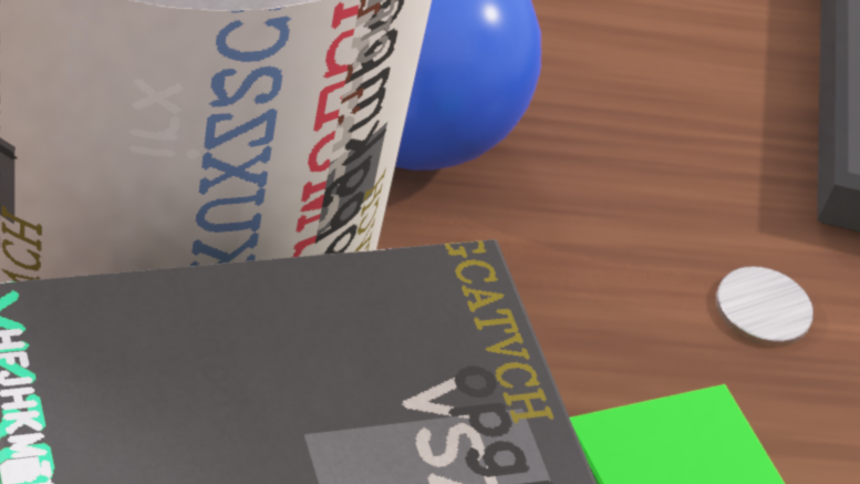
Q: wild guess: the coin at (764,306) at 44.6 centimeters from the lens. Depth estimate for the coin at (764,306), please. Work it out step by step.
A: Real size ≈ 1.8 cm
Opposite edges: (721, 285), (808, 328)
Apparent size = √((808 − 721)² + (328 − 285)²) = 97 px
Focal length ≈ 1870 px
Distance from the camera = focal length × real size ÷ apparent size = 1870 × 1.8 ÷ 97 = 34.7 cm
